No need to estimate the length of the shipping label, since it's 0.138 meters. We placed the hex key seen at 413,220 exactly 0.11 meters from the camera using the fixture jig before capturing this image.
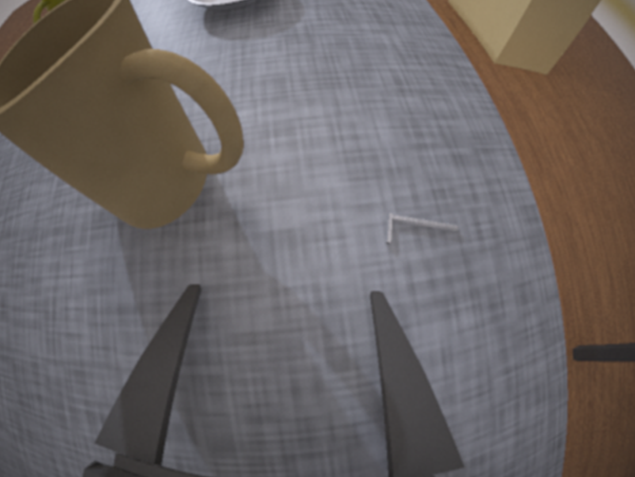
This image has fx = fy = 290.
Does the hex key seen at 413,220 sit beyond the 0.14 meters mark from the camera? no
